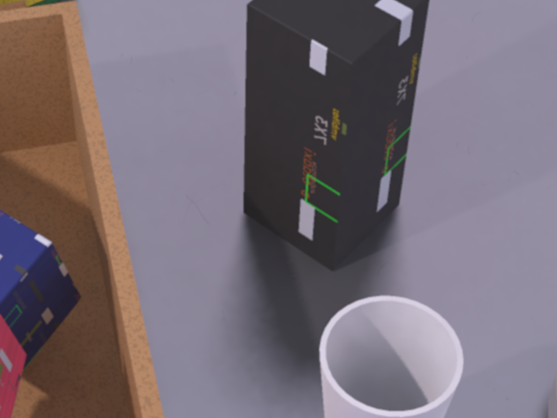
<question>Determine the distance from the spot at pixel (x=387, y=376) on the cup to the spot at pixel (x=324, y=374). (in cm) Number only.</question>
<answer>8.2</answer>
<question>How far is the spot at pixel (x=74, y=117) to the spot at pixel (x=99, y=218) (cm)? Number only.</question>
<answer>14.5</answer>
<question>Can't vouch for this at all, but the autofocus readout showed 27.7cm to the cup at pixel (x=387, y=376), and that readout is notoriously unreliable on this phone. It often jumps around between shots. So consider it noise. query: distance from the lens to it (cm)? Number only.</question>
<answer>77.1</answer>
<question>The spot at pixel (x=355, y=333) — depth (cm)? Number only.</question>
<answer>74</answer>
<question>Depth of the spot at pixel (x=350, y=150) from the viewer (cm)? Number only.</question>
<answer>79.8</answer>
